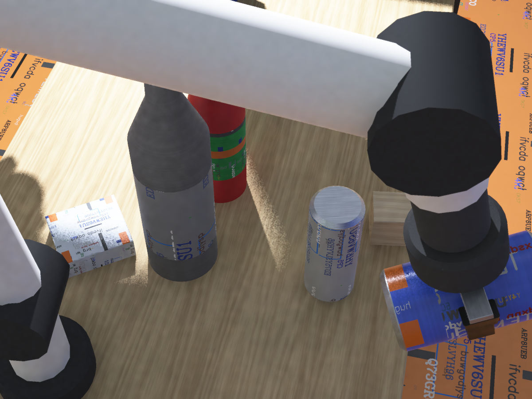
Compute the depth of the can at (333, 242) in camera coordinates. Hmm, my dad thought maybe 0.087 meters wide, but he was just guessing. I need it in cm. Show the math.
True size: about 5.1 cm
Edges: (307, 241), (359, 245)
Size in the image = sqrt((359 - 307)^2 + (245 - 241)^2) = 52 px
Focal length: about 840 px
Distance = focal length * true size / size in the image = 840 * 5.1 / 52 = 82.4 cm
